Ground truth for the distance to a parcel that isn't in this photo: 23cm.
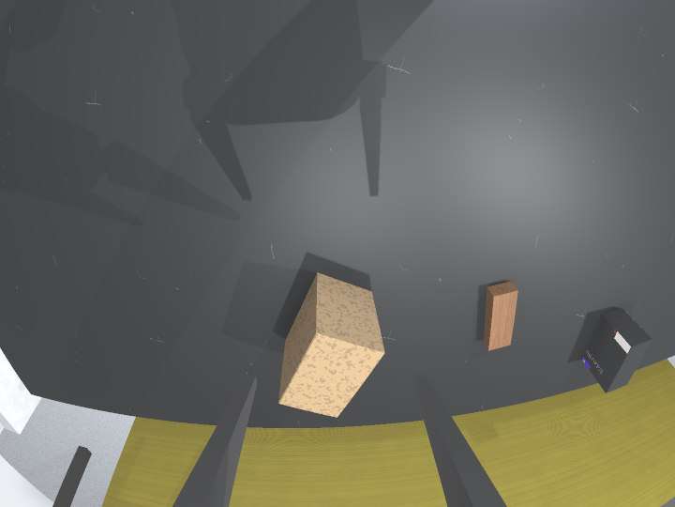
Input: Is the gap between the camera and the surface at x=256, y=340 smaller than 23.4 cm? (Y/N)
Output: N
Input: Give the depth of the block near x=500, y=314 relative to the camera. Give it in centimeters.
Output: 30
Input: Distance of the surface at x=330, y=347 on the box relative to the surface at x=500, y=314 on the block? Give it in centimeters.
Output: 17.6
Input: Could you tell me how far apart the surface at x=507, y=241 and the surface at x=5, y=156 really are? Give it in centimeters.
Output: 48.8
